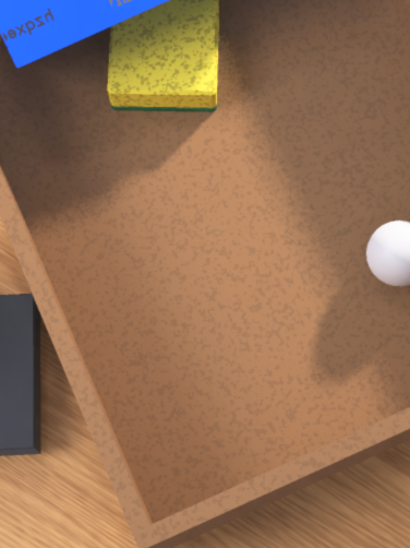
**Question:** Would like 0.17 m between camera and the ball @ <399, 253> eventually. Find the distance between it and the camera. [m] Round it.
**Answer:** Approximately 0.73 m.

